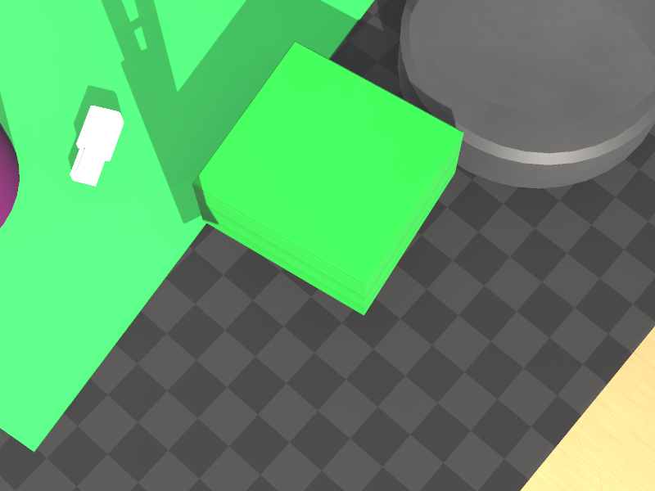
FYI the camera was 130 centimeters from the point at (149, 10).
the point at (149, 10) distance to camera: 130 centimeters
